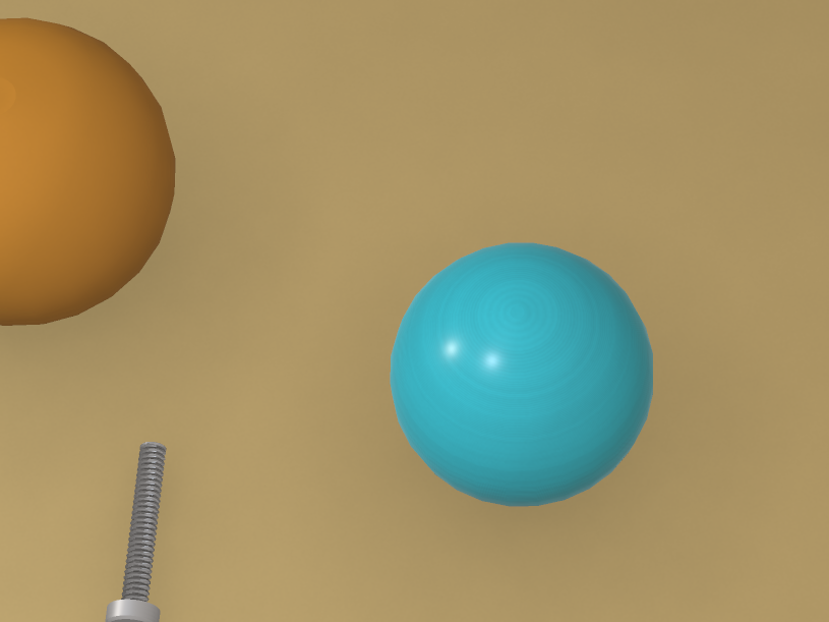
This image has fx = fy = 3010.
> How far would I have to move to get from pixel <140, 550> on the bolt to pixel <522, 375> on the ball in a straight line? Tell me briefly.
roughly 0.097 meters
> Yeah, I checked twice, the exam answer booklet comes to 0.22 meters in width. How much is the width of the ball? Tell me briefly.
Somewhere near 0.055 meters.
